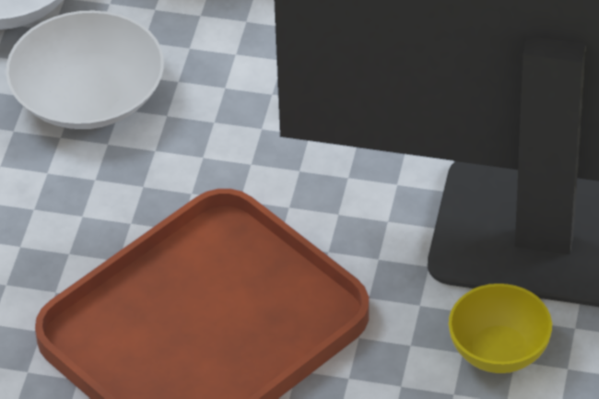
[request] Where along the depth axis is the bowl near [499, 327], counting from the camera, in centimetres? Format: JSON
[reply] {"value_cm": 276}
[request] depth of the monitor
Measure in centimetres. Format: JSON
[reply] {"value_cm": 264}
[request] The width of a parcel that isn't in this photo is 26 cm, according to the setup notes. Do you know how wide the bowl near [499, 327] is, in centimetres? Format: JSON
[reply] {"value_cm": 10}
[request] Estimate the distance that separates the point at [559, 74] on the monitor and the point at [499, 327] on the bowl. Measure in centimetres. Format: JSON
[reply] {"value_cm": 28}
